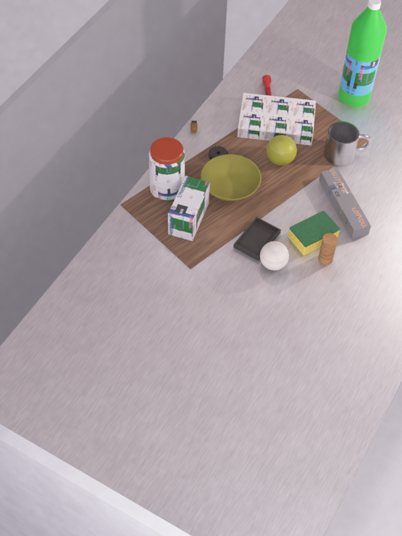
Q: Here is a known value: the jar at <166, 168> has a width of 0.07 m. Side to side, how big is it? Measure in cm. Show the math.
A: Real size = 7.0 cm (as stated)
Answer: 7.0 cm
